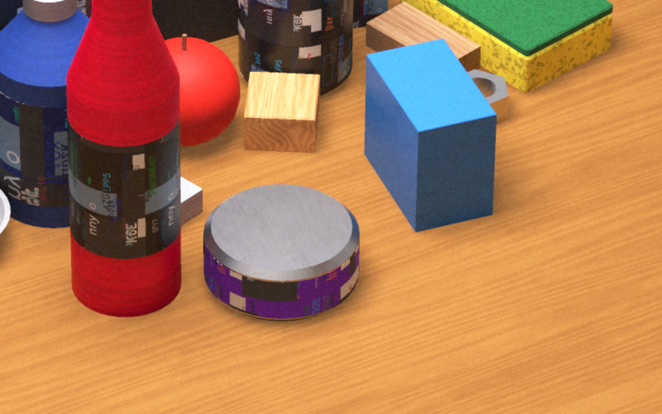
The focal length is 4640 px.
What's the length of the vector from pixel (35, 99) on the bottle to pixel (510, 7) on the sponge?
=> 32 centimeters
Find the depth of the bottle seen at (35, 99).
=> 253 centimeters
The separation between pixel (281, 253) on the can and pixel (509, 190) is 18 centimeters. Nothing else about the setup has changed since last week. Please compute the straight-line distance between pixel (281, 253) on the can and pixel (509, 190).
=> 18 centimeters
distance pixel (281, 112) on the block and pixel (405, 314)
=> 18 centimeters
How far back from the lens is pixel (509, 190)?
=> 278 centimeters
